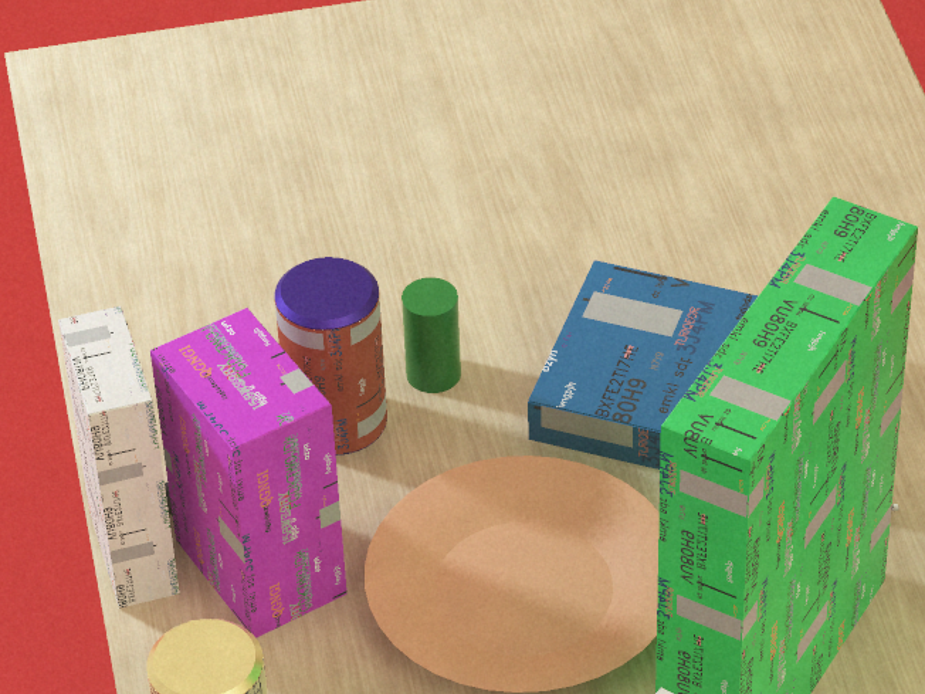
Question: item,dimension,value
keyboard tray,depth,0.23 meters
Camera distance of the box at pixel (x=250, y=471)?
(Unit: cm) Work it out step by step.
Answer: Real size ≈ 19.9 cm
Endpoints: (232, 314), (274, 628)
Size in pixels = sqrt((274 - 232)^2 + (628 - 314)^2) = 317 px
Focal length ≈ 3290 px
Distance from the camera = focal length * real size / size in pixels = 3290 * 19.9 / 317 = 206.5 cm
